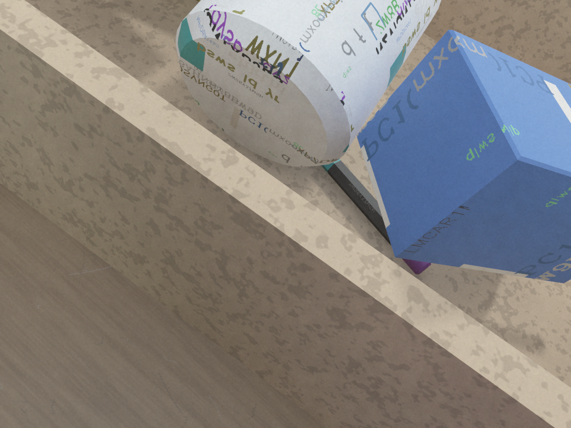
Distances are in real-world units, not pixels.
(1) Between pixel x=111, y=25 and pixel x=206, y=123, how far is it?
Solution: About 6.9 centimetres
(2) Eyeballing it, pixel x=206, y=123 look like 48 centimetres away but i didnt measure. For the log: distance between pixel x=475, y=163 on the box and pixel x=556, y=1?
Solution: About 21 centimetres
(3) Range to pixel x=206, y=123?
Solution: About 23 centimetres
